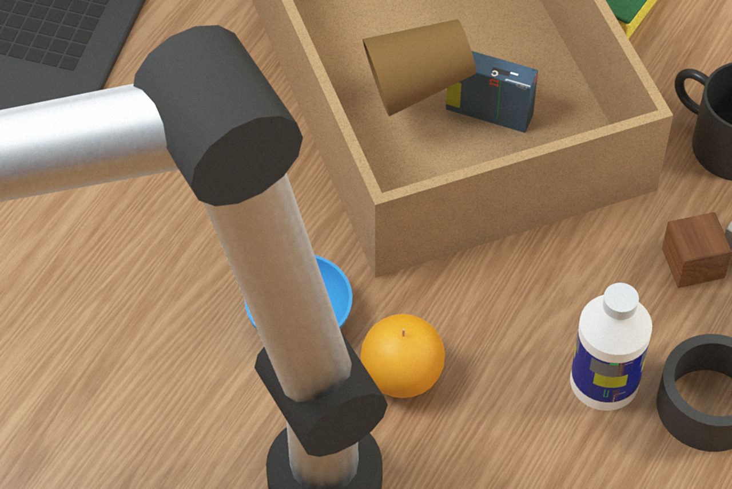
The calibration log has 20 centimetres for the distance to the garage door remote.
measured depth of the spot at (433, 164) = 186 centimetres
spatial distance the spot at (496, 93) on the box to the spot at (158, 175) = 35 centimetres
